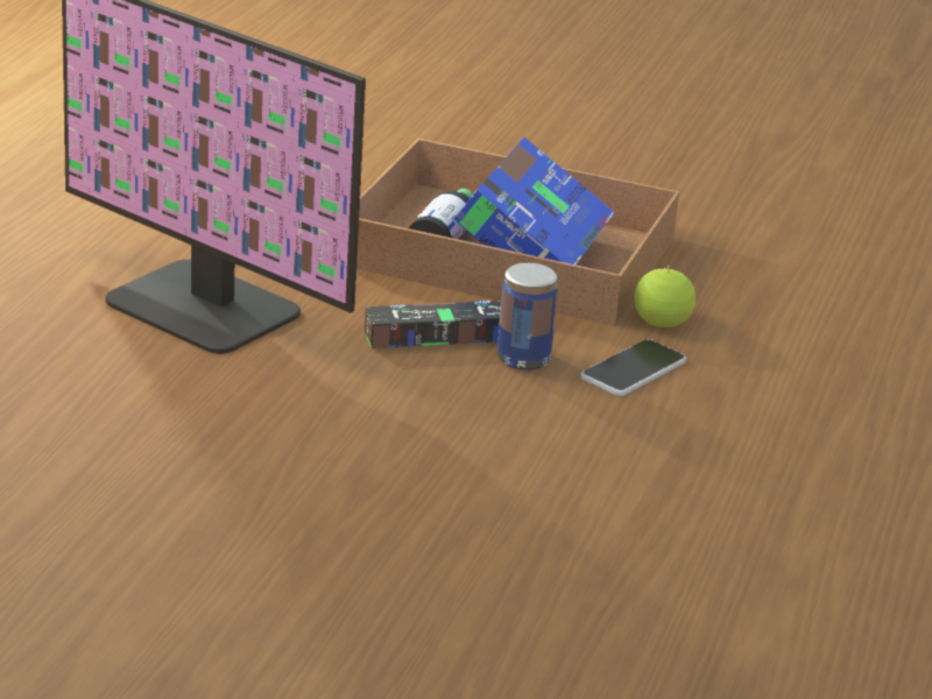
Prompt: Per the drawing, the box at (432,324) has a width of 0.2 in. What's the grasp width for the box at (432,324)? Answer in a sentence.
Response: That 0.2 in doesn't fit this picture. I'd estimate 0.2 feet.

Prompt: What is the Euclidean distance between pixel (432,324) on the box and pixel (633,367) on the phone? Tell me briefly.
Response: Approximately 0.9 feet.

